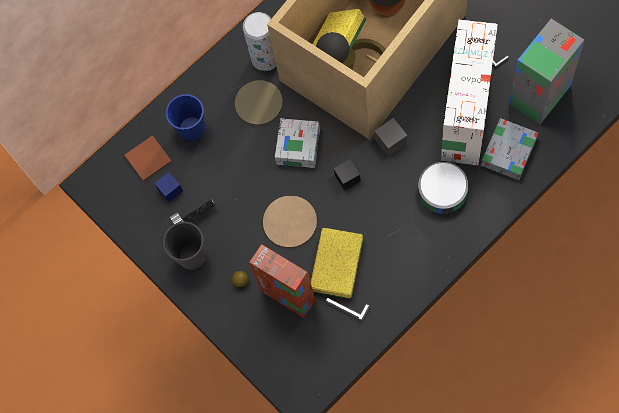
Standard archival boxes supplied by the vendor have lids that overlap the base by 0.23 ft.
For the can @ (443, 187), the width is 0.3 ft.
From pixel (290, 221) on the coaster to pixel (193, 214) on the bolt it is 0.5 ft.
